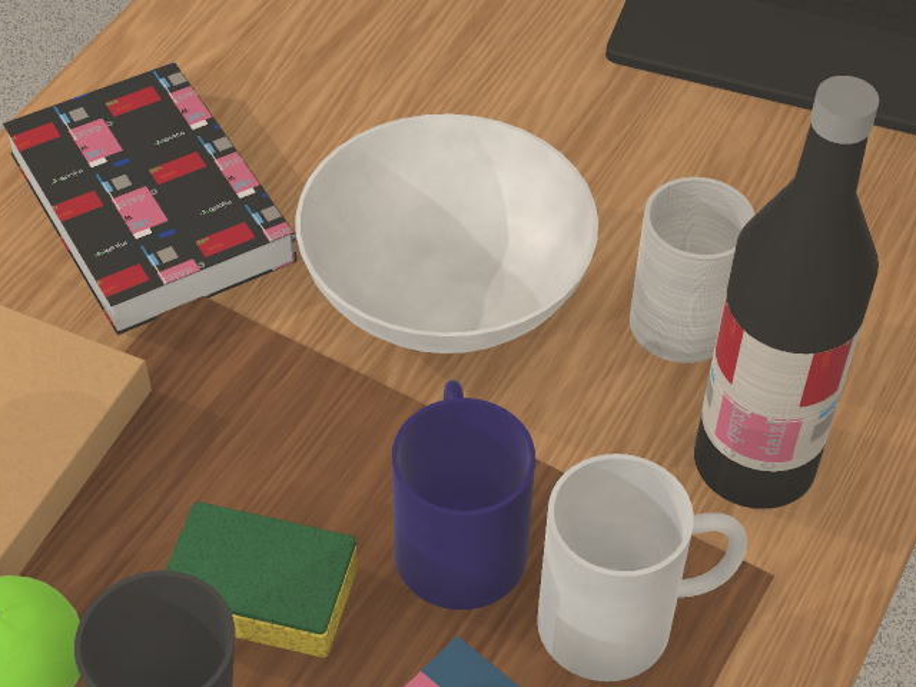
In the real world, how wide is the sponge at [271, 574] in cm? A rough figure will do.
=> Measured across, the sponge at [271, 574] comes to 7 centimetres.
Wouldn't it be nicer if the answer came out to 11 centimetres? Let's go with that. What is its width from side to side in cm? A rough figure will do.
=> The sponge at [271, 574] measures 7 centimetres across.
